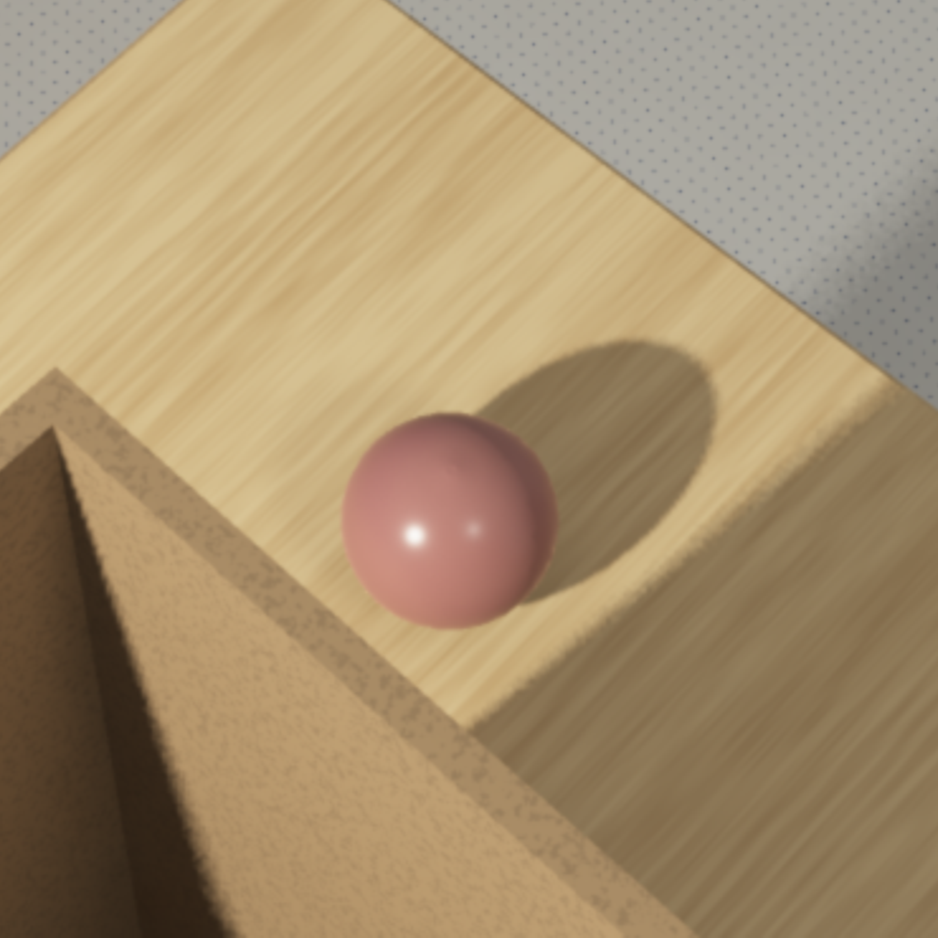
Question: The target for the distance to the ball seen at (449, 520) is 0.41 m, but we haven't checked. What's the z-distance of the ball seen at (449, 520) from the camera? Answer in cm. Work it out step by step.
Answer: Actual size ≈ 3.8 cm
Endpoints: (343, 520), (556, 520)
Apparent size = 556 - 343 = 213 px
Focal length ≈ 3520 px
Depth = focal length · actual size / apparent size = 3520 · 3.8 / 213 = 62.8 cm
